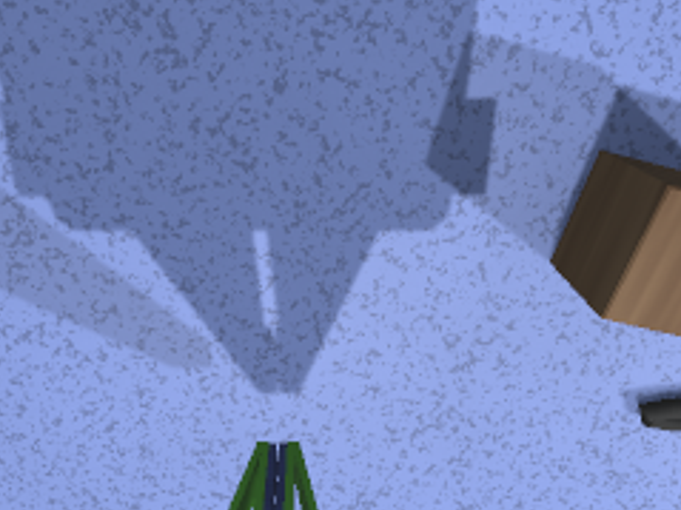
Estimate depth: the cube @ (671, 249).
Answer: 11.9 cm
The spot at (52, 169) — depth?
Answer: 13.5 cm
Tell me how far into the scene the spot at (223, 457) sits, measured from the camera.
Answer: 17.1 cm
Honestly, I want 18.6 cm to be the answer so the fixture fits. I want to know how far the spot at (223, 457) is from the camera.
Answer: 17.1 cm
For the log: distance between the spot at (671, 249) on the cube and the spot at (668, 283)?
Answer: 0.7 cm
